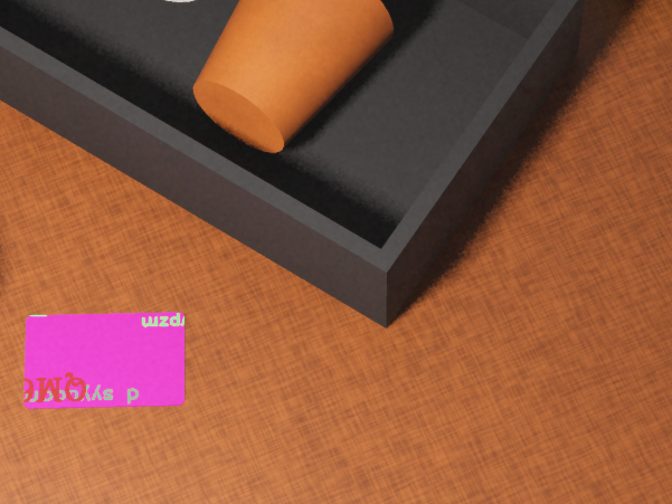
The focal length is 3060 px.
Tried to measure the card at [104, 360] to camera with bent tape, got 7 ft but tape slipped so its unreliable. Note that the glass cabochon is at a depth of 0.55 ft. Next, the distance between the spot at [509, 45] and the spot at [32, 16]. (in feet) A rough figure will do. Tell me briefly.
It comes to 1 ft.

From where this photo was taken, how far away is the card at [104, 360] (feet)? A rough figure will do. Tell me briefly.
About 5 ft from the camera.

